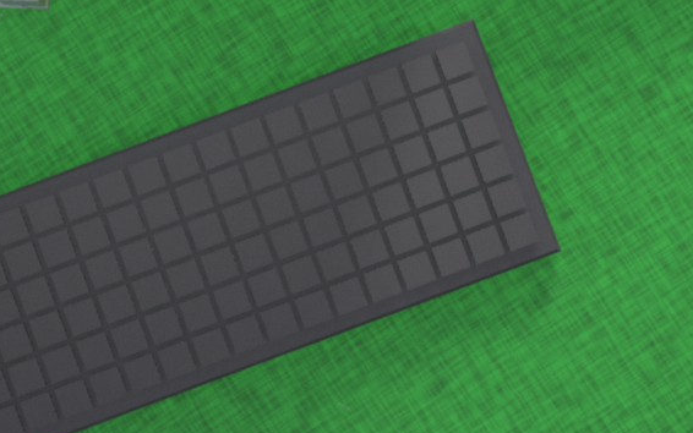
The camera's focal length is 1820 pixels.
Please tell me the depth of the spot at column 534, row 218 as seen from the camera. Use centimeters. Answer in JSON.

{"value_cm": 95.6}

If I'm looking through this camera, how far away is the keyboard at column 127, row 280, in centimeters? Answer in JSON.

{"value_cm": 94.5}

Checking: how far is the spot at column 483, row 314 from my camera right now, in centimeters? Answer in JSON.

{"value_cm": 97}

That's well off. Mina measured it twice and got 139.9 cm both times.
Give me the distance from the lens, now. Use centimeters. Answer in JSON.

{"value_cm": 139.9}

